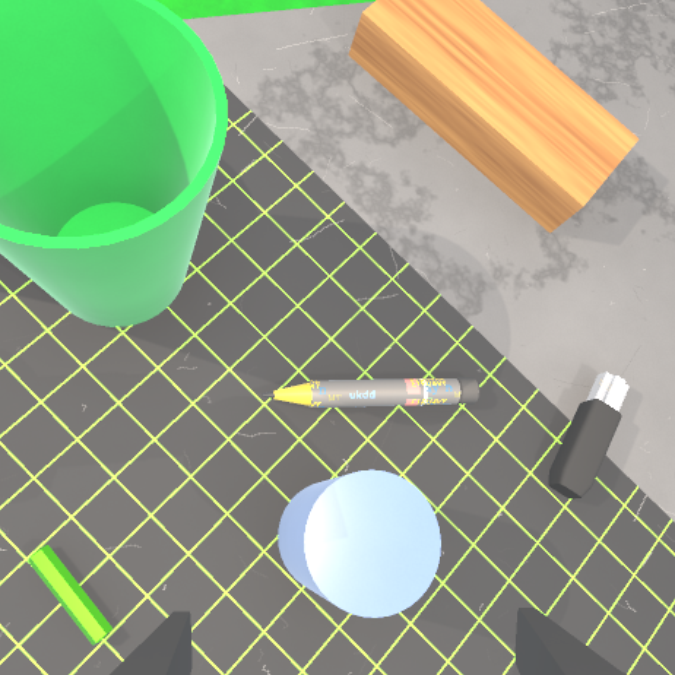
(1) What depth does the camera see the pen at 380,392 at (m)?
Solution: 0.254 meters
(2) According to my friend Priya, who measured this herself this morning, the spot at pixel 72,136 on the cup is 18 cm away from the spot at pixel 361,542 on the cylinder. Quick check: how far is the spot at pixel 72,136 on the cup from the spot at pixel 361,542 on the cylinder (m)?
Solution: 0.18 meters
